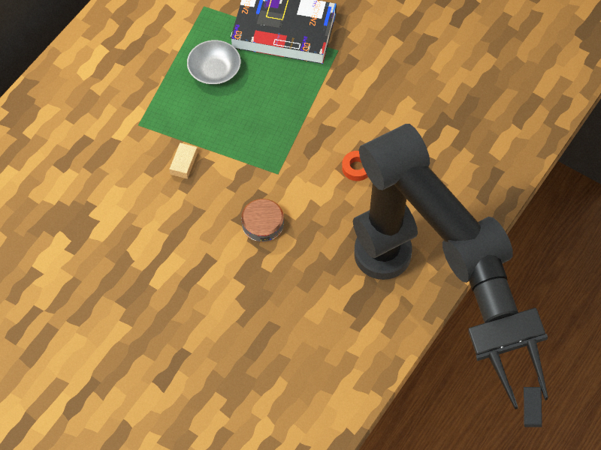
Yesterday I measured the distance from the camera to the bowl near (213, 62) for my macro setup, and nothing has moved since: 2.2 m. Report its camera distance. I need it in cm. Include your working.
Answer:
Distance from the camera = 220.0 cm, as given
So the depth is 220.0 cm.
